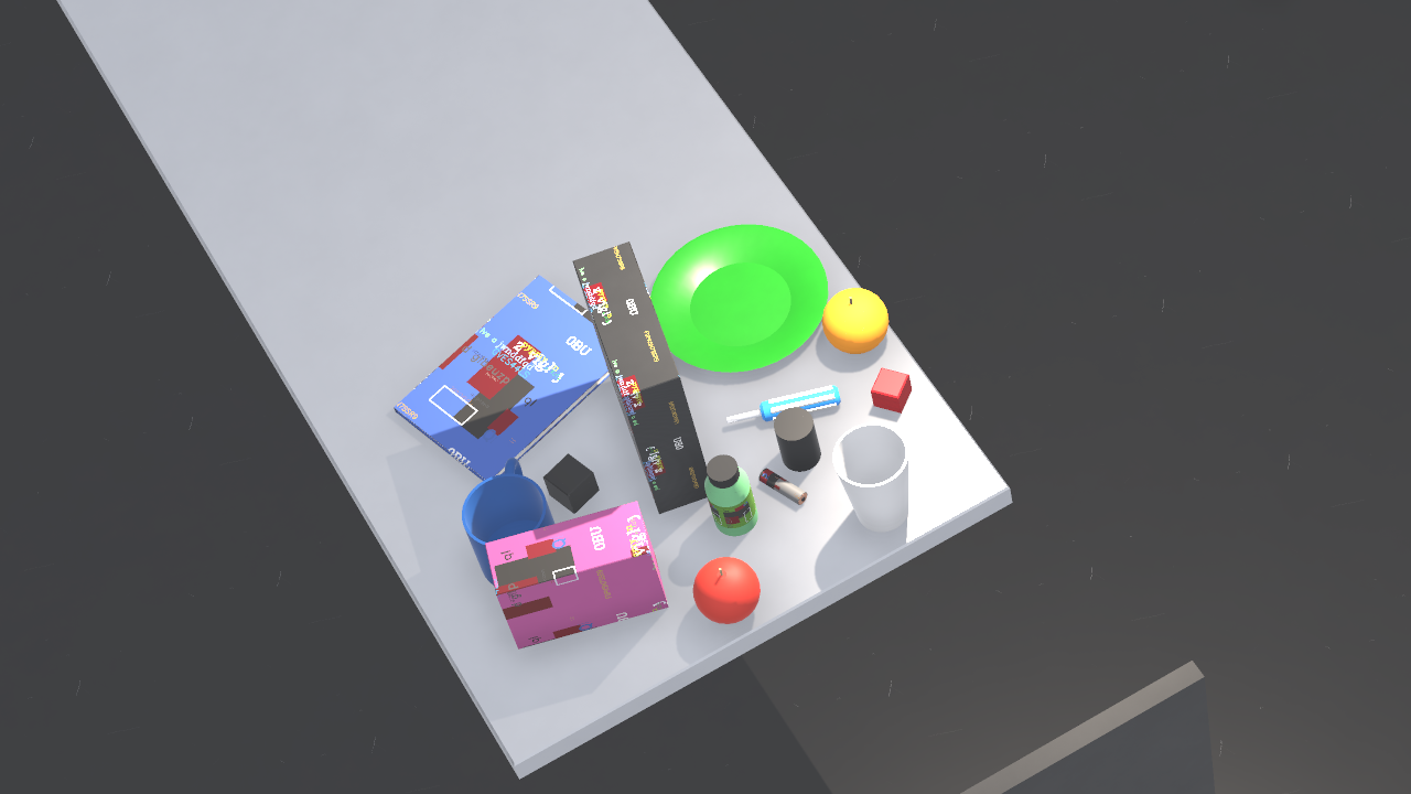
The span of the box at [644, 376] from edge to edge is 6 cm.
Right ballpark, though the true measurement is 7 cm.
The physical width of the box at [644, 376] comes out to 7 cm.
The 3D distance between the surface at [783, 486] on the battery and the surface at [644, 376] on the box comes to 25 cm.
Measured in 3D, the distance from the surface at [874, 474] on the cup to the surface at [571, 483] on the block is 34 cm.
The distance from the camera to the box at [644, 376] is 382 cm.
